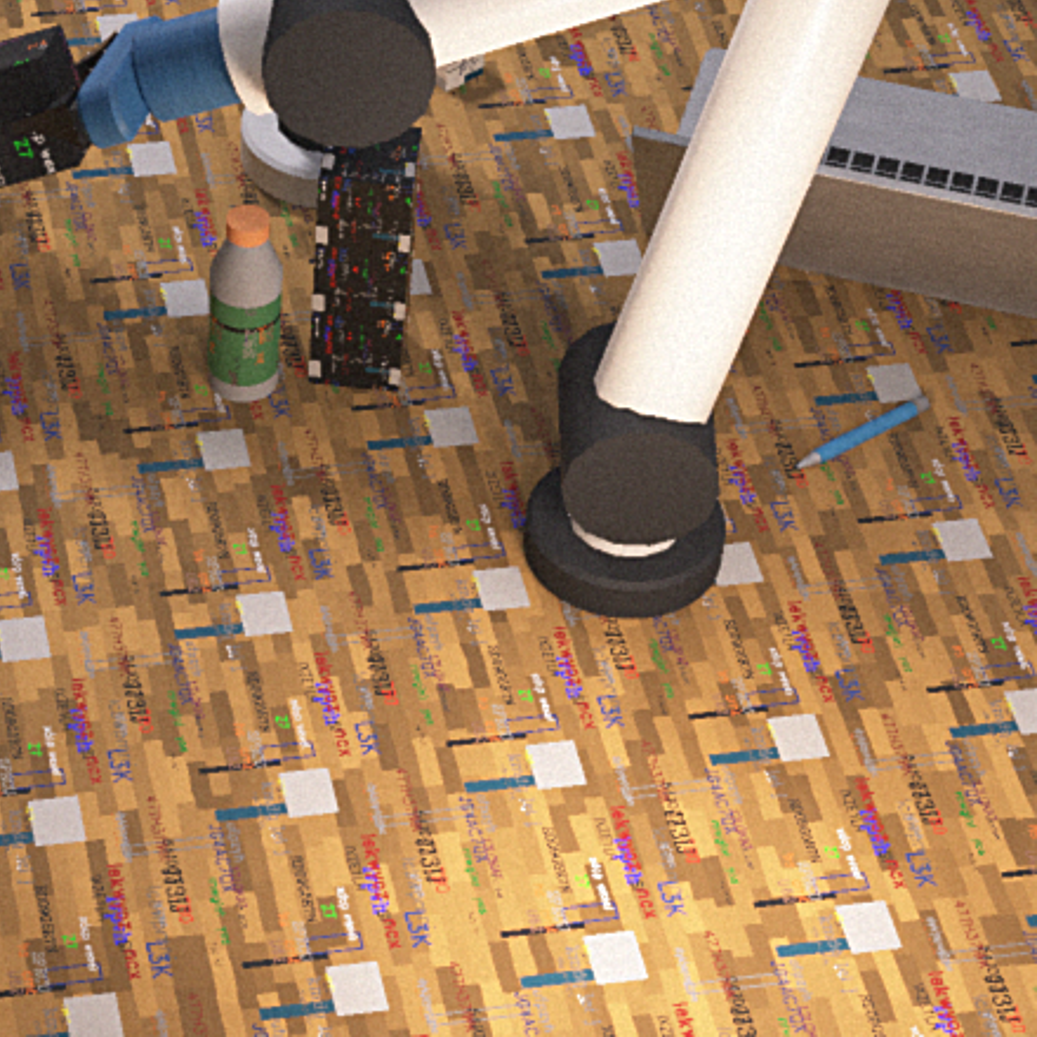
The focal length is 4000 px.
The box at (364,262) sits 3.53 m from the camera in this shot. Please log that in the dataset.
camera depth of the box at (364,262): 3.53 m
